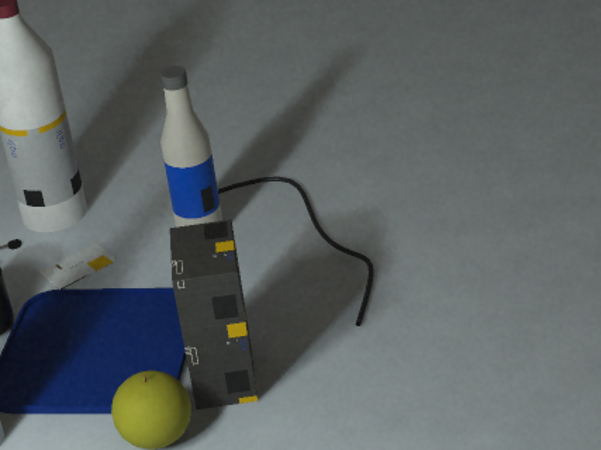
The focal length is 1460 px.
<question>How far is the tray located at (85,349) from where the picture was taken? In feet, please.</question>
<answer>5.5 ft.</answer>
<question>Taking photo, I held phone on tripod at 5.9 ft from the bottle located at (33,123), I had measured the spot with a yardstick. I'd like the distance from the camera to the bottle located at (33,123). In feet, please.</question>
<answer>5.9 ft.</answer>
